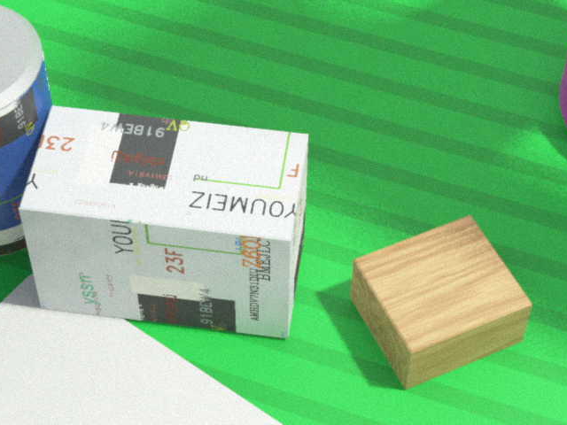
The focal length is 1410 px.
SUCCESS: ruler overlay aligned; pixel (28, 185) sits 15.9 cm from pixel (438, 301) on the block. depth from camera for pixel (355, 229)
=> approx. 58.8 cm
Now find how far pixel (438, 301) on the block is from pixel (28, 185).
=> 15.9 cm
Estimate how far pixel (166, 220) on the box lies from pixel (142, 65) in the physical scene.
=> approx. 15.6 cm
